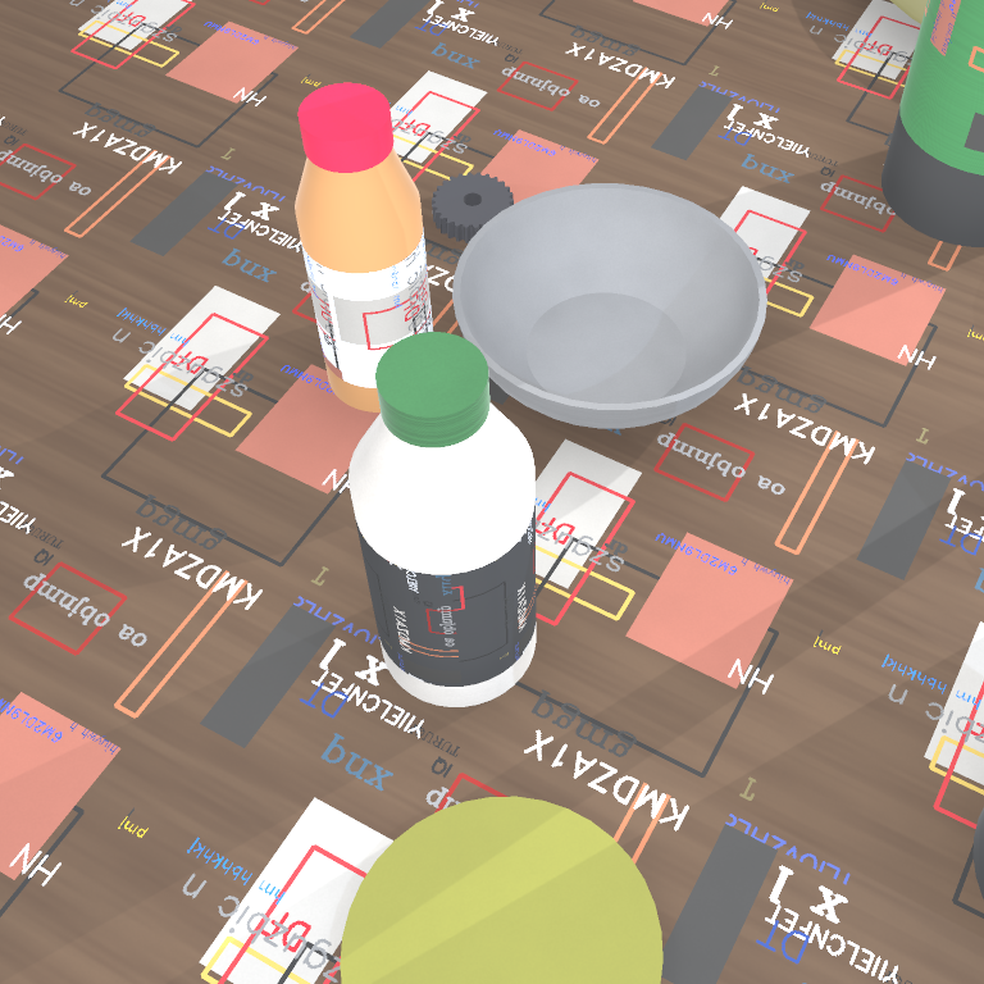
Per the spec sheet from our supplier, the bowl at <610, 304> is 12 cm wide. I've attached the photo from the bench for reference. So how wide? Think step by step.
Real size = 12.0 cm (your figure)
So the width is 12.0 cm.
